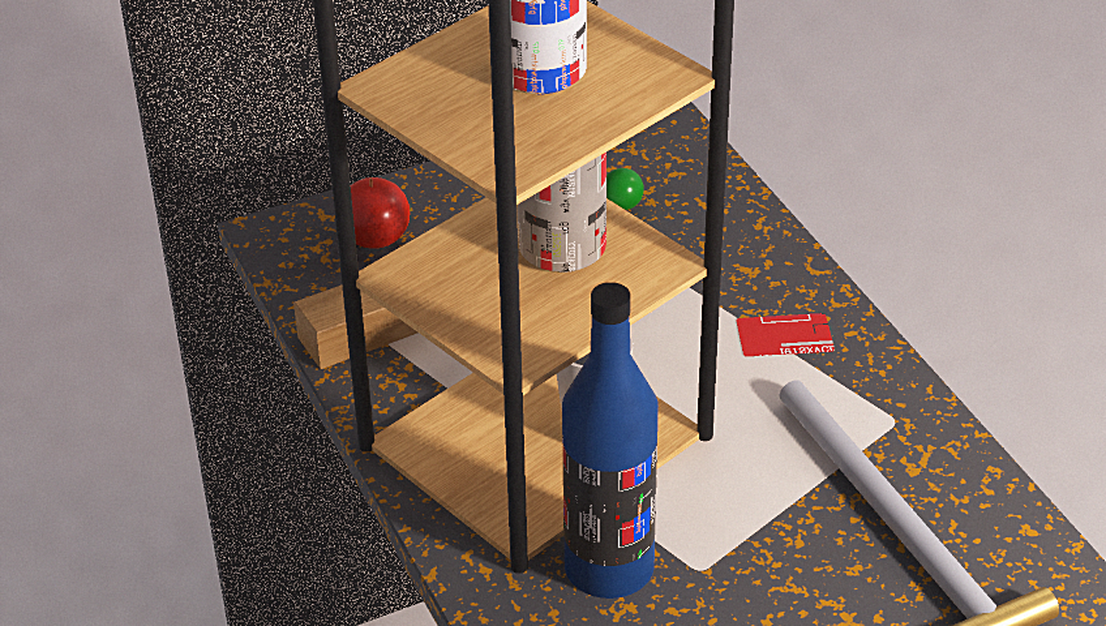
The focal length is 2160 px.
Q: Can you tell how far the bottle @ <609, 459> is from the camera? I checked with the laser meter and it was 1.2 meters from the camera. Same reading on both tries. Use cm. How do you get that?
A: Distance = 120.0 cm (given)
Answer: 120.0 cm
